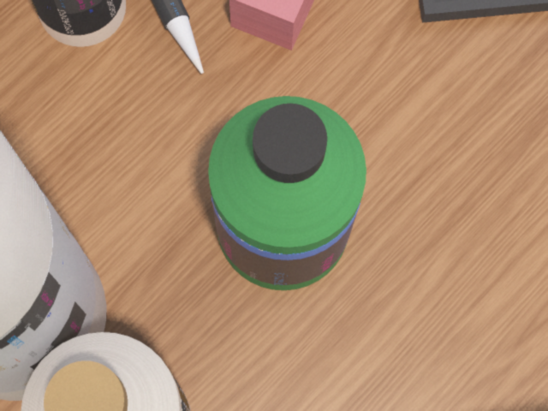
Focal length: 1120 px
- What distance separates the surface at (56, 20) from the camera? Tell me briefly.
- Roughly 58.3 cm.
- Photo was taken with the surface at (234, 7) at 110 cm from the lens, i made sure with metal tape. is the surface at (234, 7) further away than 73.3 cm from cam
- yep
